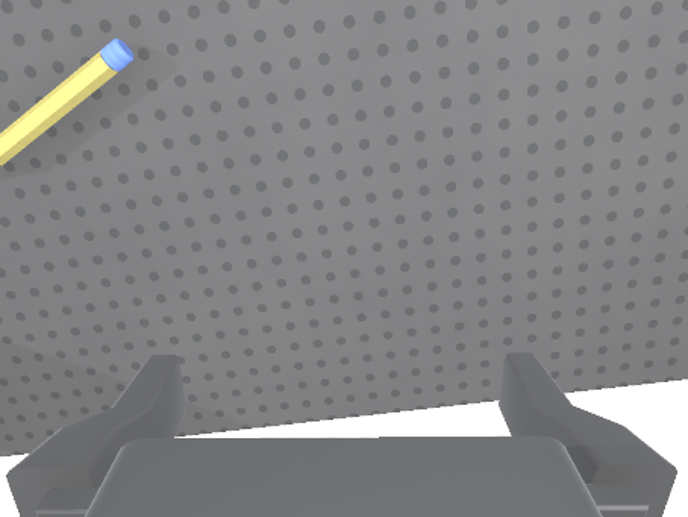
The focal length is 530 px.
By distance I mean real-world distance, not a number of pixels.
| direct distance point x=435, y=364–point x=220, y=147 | 16cm |
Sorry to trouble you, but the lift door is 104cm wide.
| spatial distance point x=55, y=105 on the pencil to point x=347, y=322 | 17cm |
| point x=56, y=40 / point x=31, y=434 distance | 22cm |
